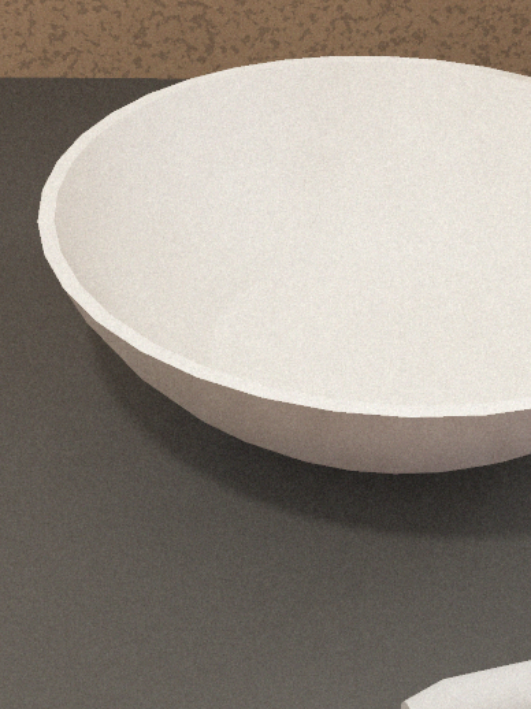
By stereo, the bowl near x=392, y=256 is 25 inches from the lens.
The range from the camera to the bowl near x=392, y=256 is 25 inches.
